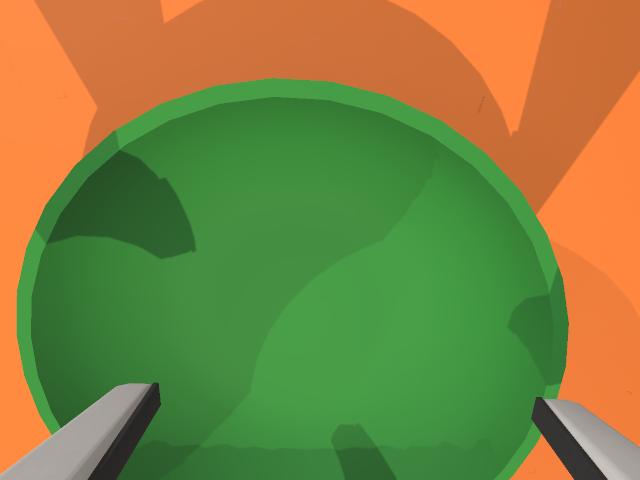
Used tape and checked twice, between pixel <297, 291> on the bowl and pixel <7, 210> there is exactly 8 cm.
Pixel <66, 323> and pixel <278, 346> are 5 cm apart.
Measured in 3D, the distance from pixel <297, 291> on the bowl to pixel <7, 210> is 8 cm.
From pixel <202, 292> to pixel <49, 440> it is 5 cm.
